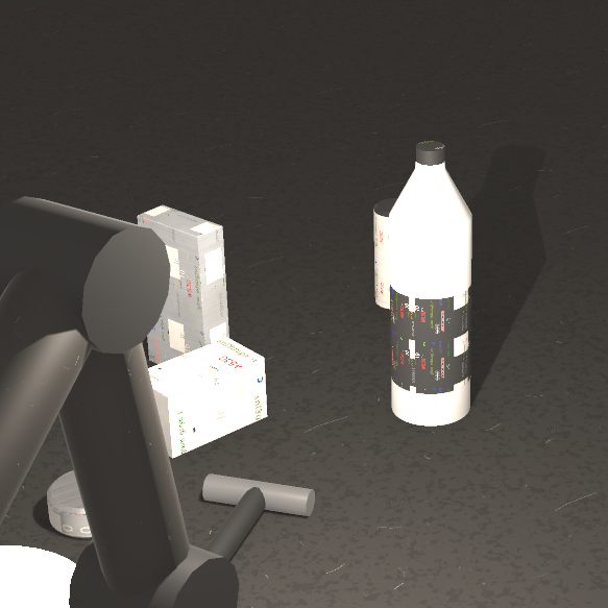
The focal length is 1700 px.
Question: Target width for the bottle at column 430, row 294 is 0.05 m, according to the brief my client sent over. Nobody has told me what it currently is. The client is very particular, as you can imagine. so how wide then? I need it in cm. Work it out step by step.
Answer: Distance from the camera ≈ 180.9 cm
Opposite edges: (390, 283), (470, 283)
Size in the image = 470 - 390 = 80 px
Real size = distance from the camera * size in the image / focal length = 180.9 * 80 / 1700 = 8.5 cm
